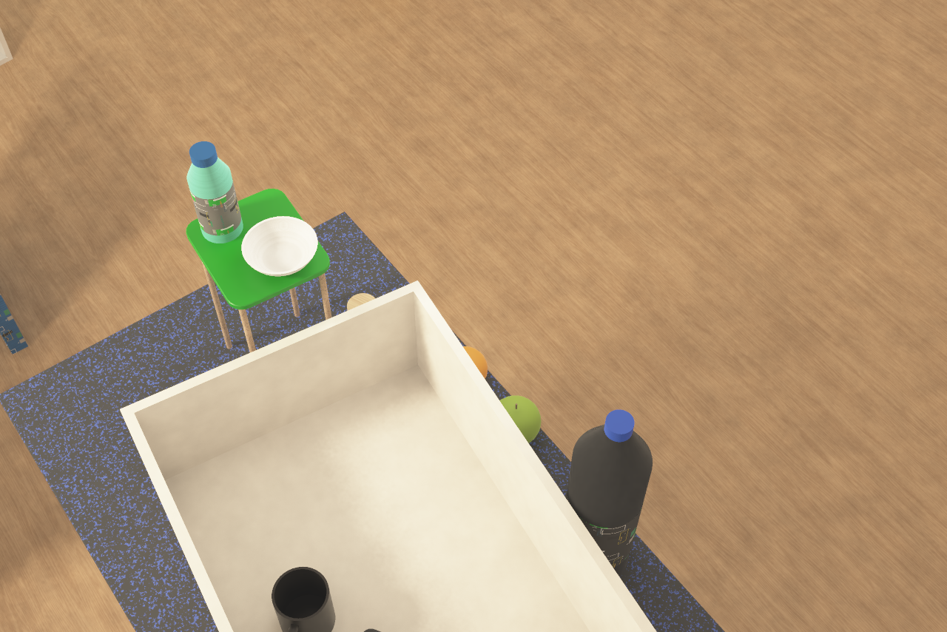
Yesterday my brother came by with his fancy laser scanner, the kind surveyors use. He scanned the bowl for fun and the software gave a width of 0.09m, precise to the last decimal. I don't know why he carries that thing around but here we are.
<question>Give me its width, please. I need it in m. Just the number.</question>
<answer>0.09</answer>
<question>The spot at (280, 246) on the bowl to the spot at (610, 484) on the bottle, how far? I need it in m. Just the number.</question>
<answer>0.5</answer>
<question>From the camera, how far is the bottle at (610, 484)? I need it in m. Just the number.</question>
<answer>1.24</answer>
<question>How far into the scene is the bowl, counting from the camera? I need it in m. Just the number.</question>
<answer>1.42</answer>
